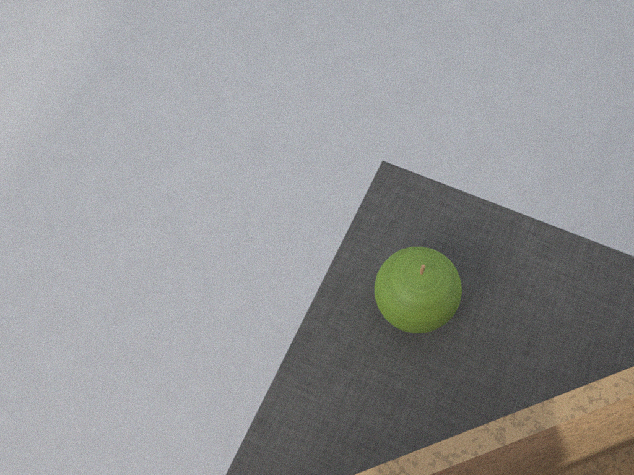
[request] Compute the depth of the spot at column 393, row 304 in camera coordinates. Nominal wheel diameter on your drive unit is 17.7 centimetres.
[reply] 64.4 centimetres
